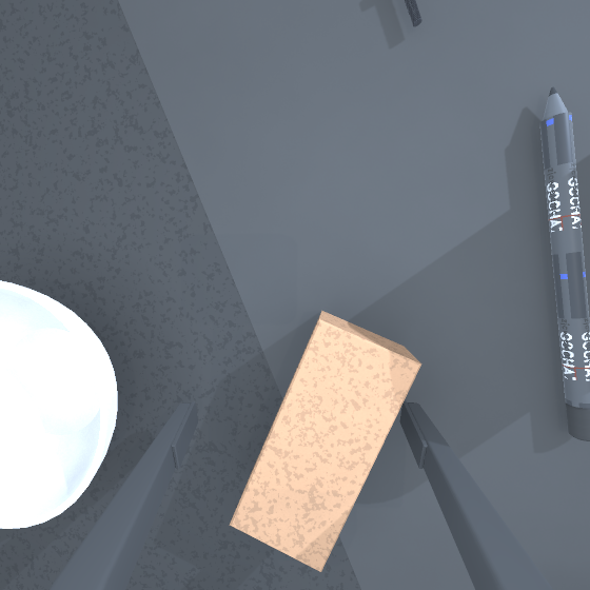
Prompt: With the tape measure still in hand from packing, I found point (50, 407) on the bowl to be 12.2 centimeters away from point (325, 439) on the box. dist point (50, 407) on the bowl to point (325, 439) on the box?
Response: 12.2 centimeters

